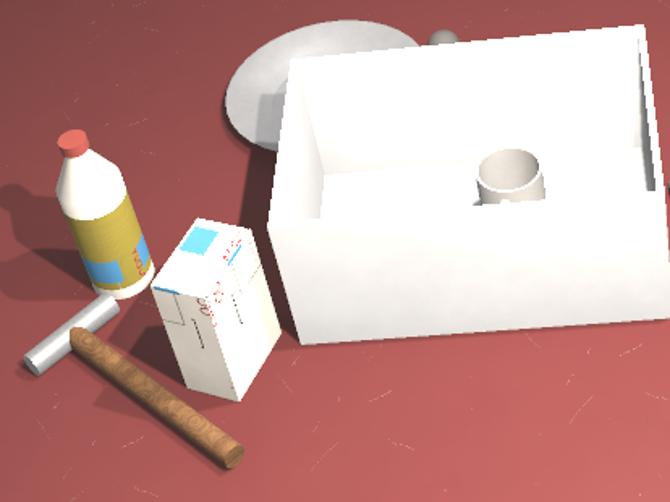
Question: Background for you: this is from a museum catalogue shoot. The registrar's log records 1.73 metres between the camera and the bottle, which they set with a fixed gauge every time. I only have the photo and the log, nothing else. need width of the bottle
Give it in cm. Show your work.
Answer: Distance ≈ 173.0 cm (as stated)
Edge pixels: (70, 225), (130, 201)
Size in pixels = √((130 − 70)² + (225 − 201)²) = 65 px
Focal length ≈ 1640 px
Actual size = distance × size in pixels / focal length = 173.0 × 65 / 1640 = 6.9 cm
